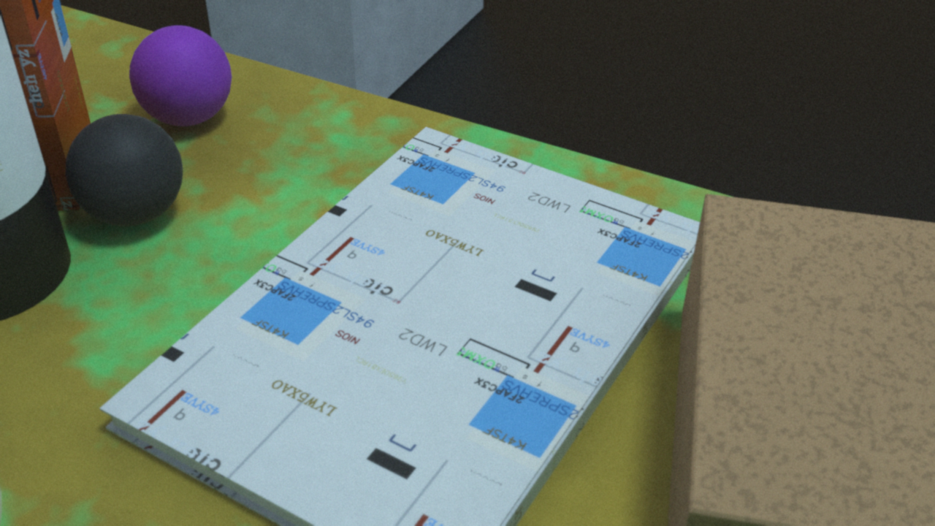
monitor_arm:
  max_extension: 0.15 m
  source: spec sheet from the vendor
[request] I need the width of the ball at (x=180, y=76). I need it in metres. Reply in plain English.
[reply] The physical width of the ball at (x=180, y=76) comes out to 0.042 m.
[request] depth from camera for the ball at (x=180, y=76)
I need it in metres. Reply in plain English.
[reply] Seen from the camera, the ball at (x=180, y=76) lies at a depth of 0.44 m.
